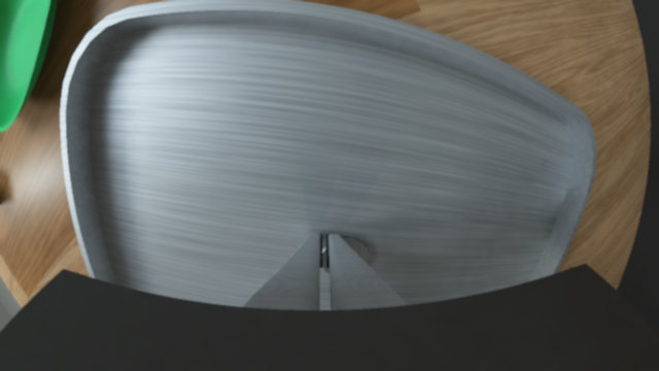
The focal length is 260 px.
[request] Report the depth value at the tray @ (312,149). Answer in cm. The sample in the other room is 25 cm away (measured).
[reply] About 10.1 cm from the camera.
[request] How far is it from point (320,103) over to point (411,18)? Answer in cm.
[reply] approx 5.5 cm
